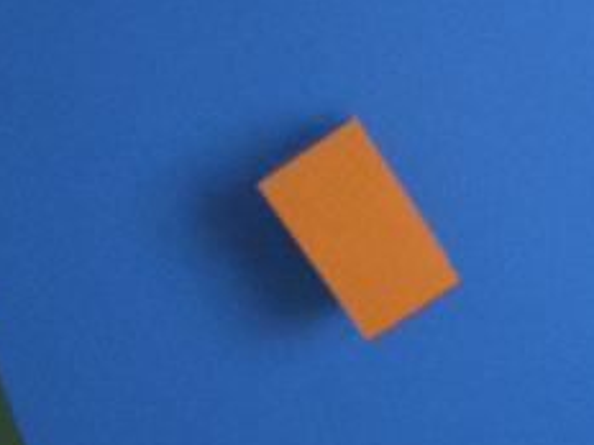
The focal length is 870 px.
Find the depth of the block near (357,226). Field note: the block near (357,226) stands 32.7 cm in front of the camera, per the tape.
32.7 cm
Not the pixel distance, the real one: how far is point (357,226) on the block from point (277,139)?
roughly 7.6 cm
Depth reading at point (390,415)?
roughly 40.4 cm
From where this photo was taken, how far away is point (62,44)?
roughly 38.5 cm
